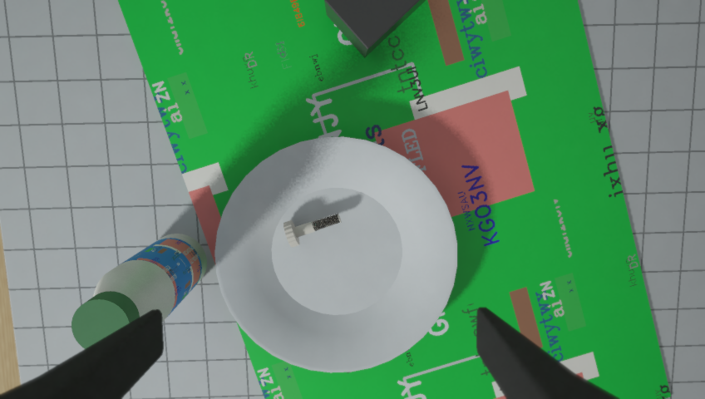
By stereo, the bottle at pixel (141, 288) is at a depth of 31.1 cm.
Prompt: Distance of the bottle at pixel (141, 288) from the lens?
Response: 31.1 cm

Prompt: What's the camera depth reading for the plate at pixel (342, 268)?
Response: 41.7 cm

